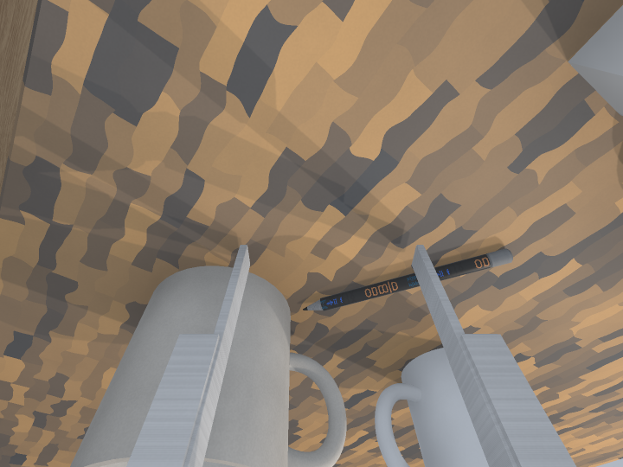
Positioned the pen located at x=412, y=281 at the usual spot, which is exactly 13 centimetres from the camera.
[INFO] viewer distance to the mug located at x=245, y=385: 9.6 centimetres
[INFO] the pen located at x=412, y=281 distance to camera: 13 centimetres
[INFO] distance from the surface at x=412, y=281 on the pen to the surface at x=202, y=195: 8.8 centimetres
